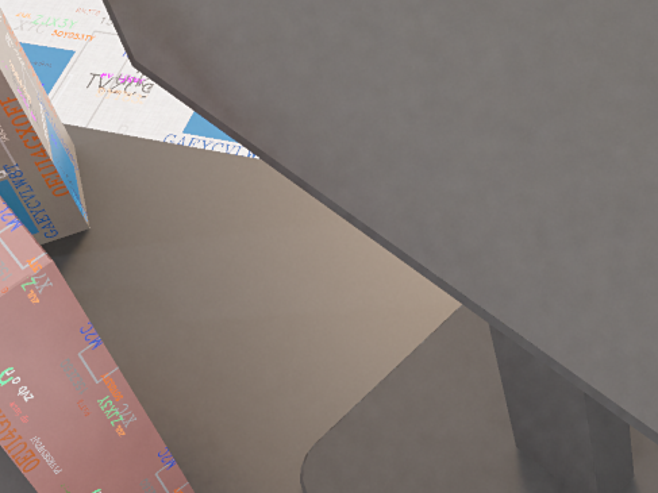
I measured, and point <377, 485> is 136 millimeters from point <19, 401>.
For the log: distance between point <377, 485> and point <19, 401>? 136 millimeters
